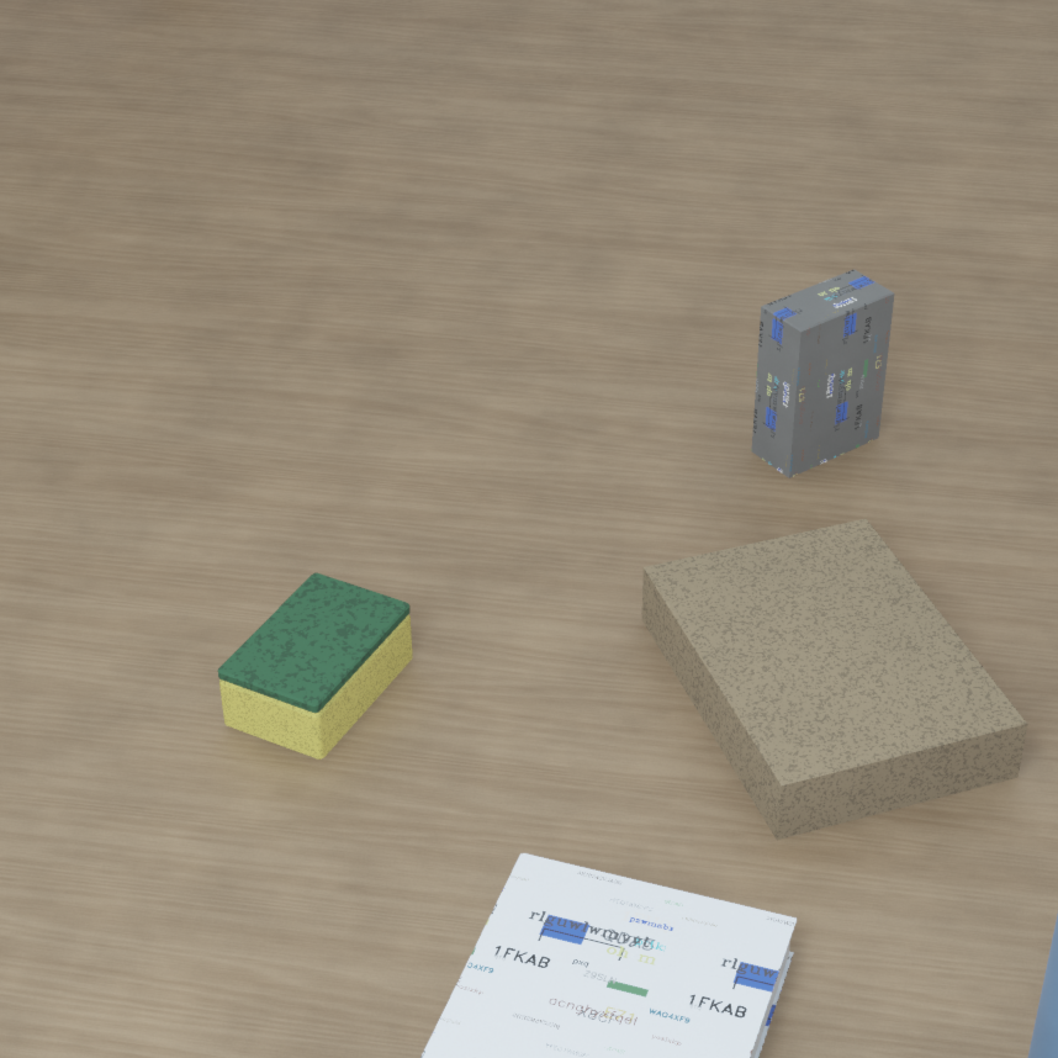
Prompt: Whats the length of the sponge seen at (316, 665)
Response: around 93 millimeters

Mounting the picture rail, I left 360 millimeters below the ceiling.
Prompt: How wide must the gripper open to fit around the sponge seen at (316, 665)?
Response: 63 millimeters, roughly.

